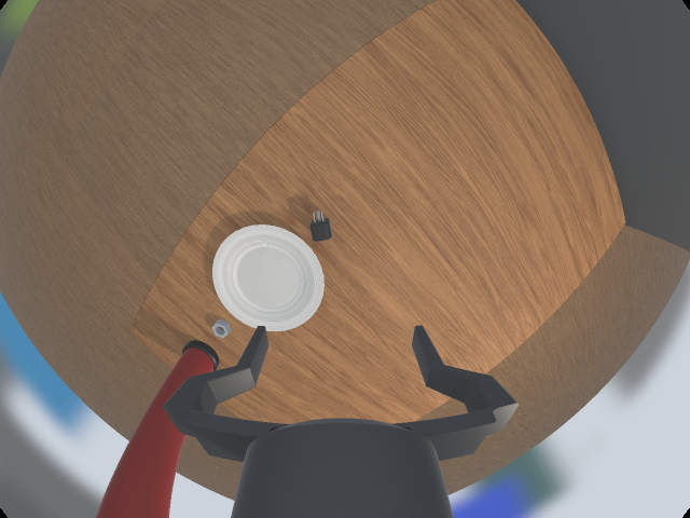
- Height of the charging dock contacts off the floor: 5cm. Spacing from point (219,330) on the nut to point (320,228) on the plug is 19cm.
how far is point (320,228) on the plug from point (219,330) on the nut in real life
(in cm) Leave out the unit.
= 19
